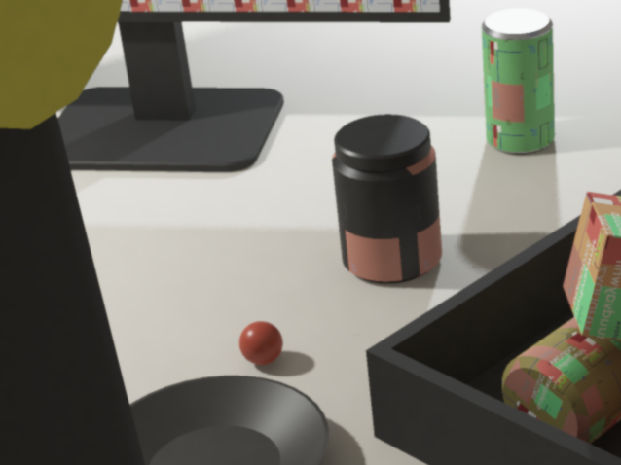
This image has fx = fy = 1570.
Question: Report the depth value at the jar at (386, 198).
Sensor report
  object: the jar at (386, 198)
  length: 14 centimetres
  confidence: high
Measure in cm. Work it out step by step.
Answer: Real size ≈ 14.0 cm, as given
Edges: (379, 115), (396, 282)
Size in pixels = √((396 - 379)² + (282 - 115)²) = 168 px
Depth = focal length · real size / size in pixels = 1570 · 14.0 / 168 = 130.8 cm
